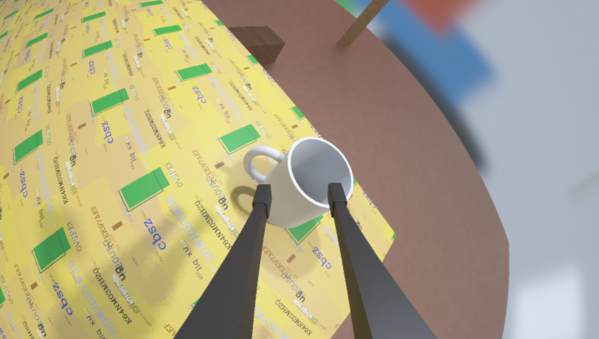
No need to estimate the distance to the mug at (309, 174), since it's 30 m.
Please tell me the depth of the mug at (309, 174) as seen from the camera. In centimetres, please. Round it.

About 30 centimeters, going by the photo. Is 30 m a typo?

